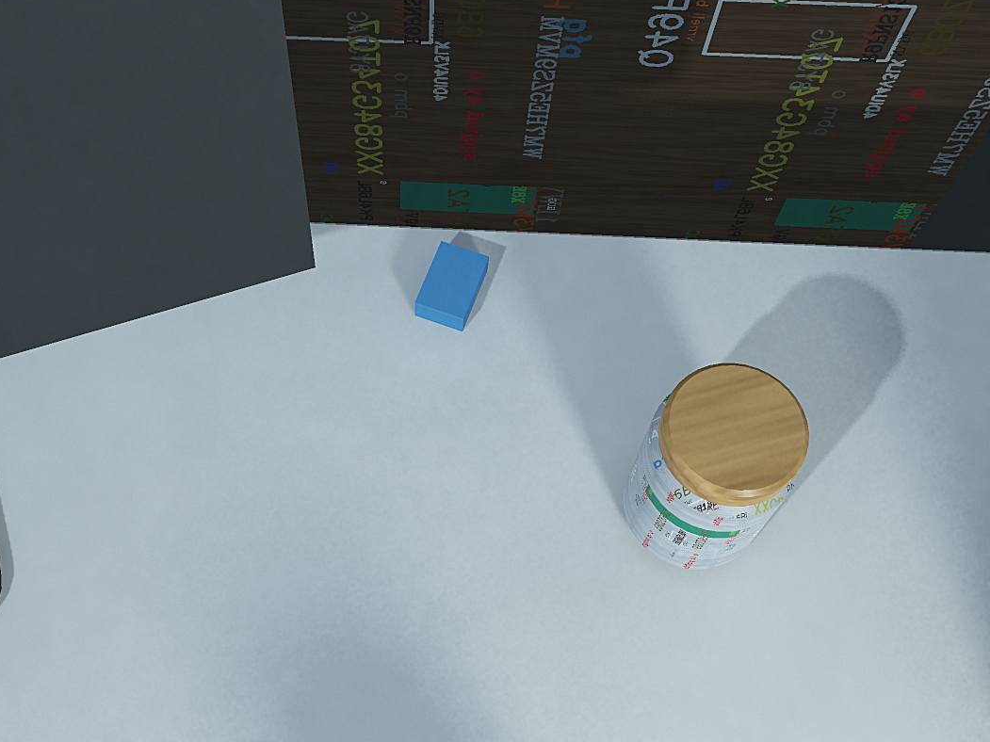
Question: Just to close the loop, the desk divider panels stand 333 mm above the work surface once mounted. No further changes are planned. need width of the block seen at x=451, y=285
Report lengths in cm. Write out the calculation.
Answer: Distance from the camera ~ 63.4 cm
Edges: (426, 275), (476, 296)
Span in pixels = sqrt((476 - 426)**2 + (296 - 275)**2) = 54 px
Focal length ~ 1340 px
True span = distance from the camera * span in pixels / focal length = 63.4 * 54 / 1340 = 2.6 cm
